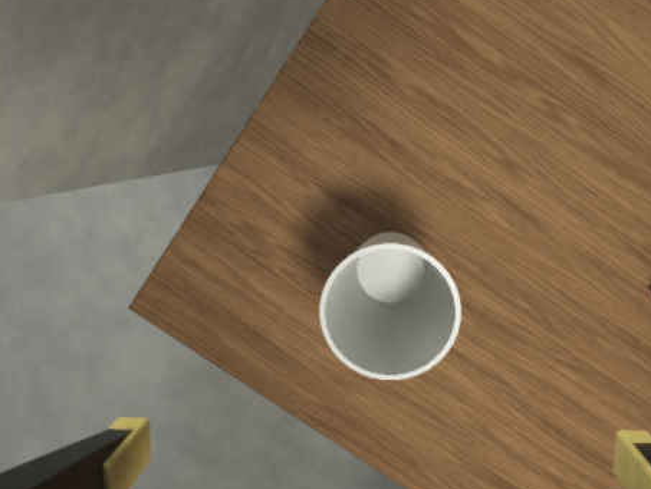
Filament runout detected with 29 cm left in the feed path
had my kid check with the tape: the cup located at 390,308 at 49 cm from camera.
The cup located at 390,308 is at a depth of 49 cm.
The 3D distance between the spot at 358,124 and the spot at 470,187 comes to 10.8 cm.
